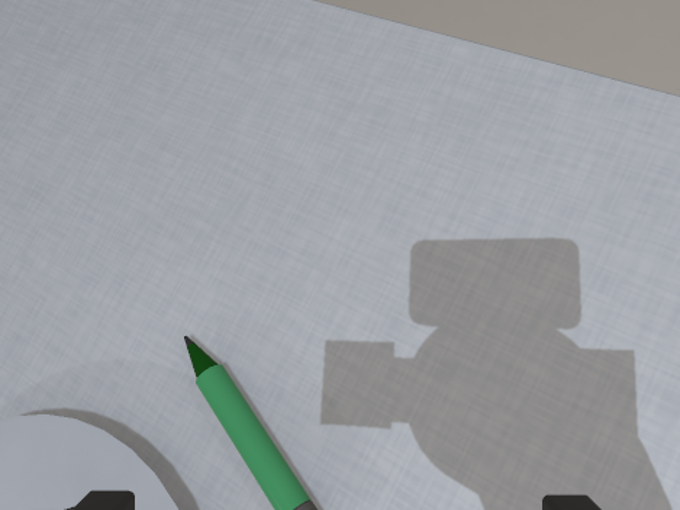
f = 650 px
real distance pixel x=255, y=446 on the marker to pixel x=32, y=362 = 18 centimeters
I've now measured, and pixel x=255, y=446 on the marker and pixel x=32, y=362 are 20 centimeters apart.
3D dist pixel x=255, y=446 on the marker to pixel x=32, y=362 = 20 centimeters
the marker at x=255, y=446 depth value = 37.6 centimeters
